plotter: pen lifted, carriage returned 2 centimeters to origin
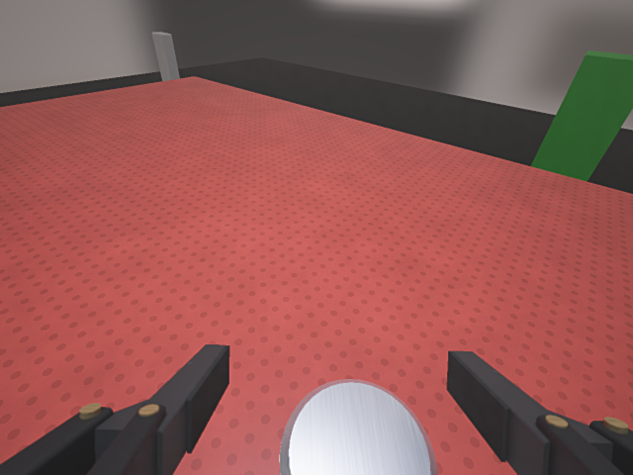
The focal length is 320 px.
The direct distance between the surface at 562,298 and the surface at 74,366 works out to 51 centimeters.
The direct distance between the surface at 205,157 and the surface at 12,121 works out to 51 centimeters.
